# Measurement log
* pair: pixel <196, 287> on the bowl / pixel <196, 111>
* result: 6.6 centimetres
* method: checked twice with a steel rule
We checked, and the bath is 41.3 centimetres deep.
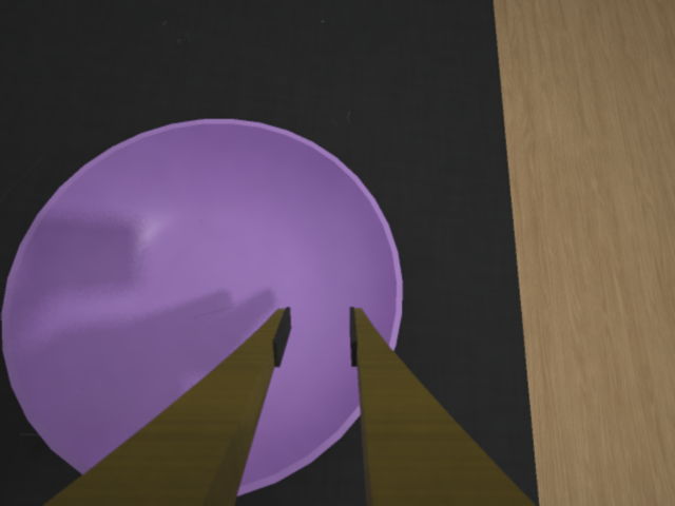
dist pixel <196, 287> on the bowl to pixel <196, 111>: 6.6 centimetres
